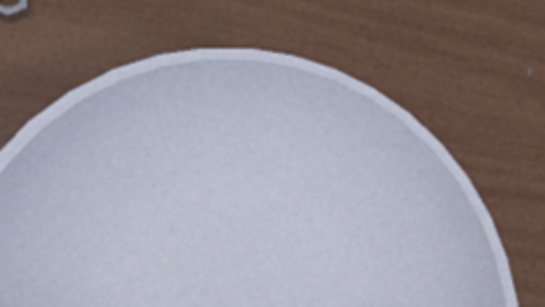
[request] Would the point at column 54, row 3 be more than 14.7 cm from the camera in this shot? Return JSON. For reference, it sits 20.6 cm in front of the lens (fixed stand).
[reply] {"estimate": true}
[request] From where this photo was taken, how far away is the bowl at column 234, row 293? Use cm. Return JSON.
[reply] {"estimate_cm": 18.2}
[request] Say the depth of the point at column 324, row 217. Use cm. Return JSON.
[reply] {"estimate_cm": 19.3}
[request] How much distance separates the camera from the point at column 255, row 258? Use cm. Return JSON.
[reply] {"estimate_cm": 18.7}
